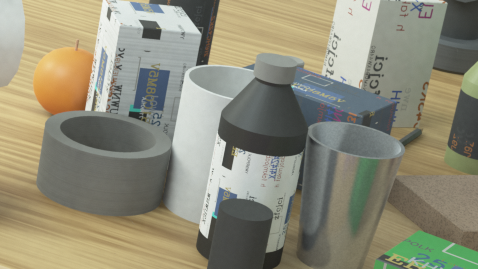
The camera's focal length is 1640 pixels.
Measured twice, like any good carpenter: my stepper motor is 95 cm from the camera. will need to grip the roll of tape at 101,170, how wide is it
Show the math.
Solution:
Distance ≈ 127.1 cm
Edge pixels: (40, 153), (165, 173)
Apparent span = √((165 − 40)² + (173 − 153)²) = 127 px
Actual span = distance × apparent span ÷ focal length = 127.1 × 127 ÷ 1640 = 9.8 cm
